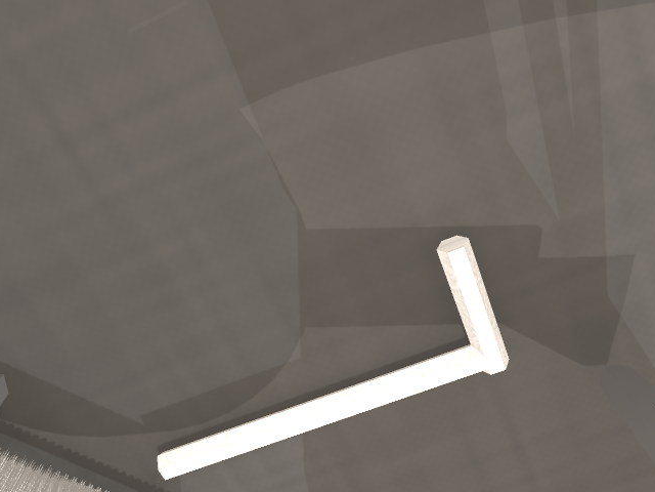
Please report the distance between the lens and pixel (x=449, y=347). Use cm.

10.8

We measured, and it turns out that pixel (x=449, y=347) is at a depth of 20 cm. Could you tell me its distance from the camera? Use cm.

20

